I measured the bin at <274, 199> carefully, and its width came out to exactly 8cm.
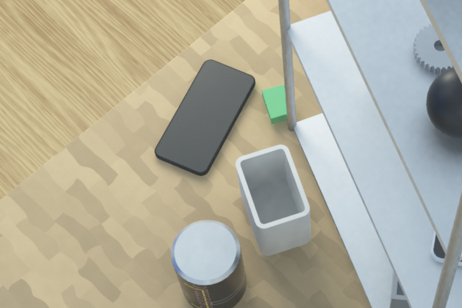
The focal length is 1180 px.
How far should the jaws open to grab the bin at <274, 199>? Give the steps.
Actual size = 8.0 cm (given)
Answer: 8.0 cm
